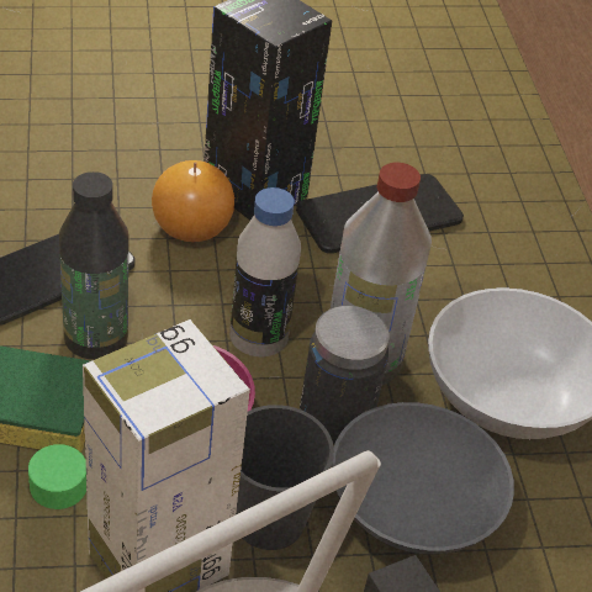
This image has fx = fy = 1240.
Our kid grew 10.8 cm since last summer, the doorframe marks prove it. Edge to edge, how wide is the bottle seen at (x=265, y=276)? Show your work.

Distance from the camera ≈ 98.7 cm
Opposite edges: (236, 268), (296, 275)
Apparent size = √((296 - 236)² + (275 - 268)²) = 60 px
Actual size = distance from the camera × apparent size / focal length = 98.7 × 60 / 1240 = 4.8 cm
